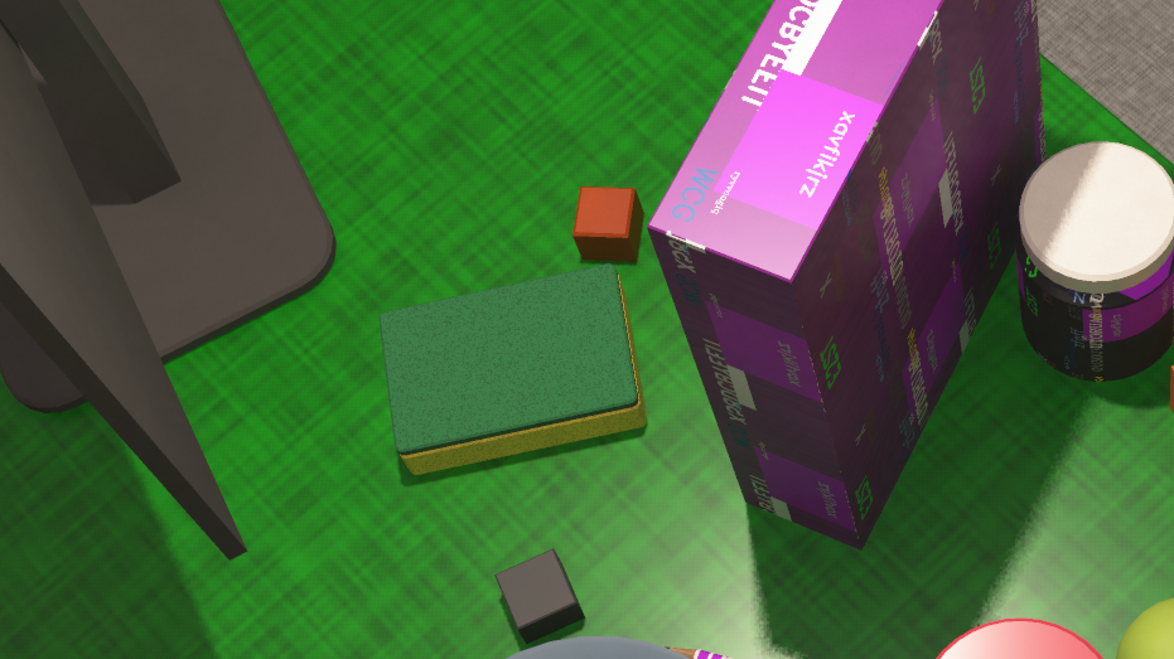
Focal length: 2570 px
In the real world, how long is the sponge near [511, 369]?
11.3 cm
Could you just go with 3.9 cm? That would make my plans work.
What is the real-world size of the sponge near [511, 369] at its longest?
11.3 cm
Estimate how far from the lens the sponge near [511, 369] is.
115.7 cm
